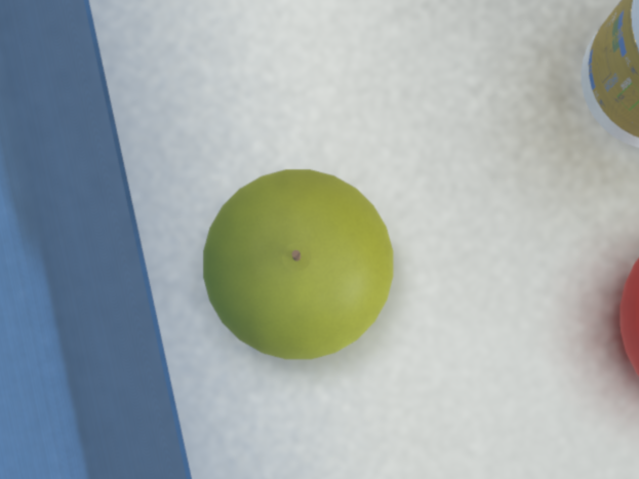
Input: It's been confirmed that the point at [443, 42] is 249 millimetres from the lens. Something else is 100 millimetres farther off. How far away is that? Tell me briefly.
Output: That comes to 349 millimetres.
